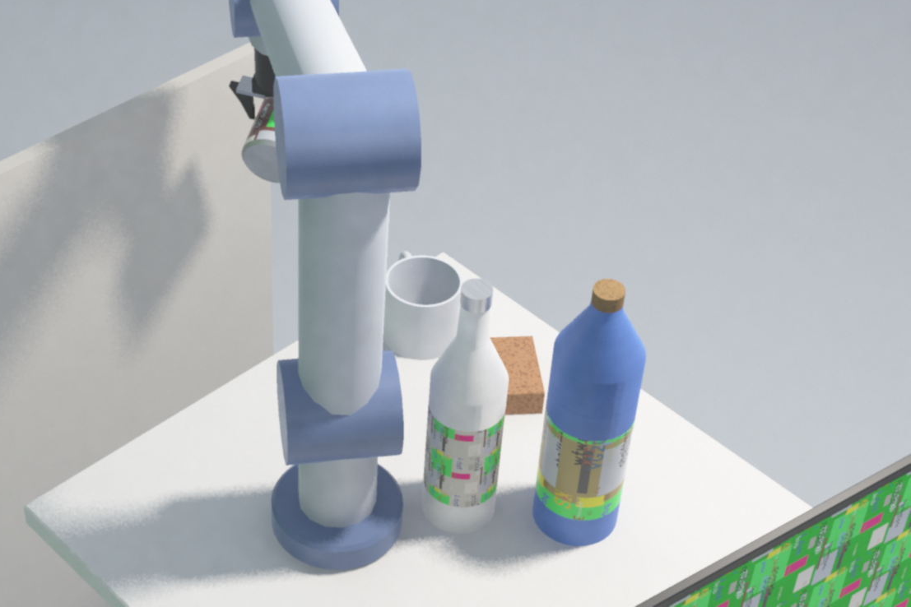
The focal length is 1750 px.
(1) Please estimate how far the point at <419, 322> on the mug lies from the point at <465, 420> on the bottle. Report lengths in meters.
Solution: ~0.28 m
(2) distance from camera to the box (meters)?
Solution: 1.92 m.
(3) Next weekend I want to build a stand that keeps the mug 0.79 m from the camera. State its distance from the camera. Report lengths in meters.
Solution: It's roughly 1.94 m from the lens.
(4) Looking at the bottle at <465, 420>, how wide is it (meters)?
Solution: roughly 0.07 m
